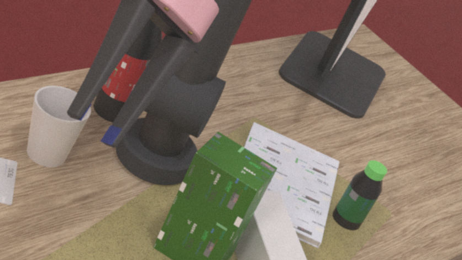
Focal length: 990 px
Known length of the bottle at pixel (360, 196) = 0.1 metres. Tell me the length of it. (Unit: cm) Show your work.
Actual span ≈ 10.0 cm (from the question)
Answer: 10.0 cm
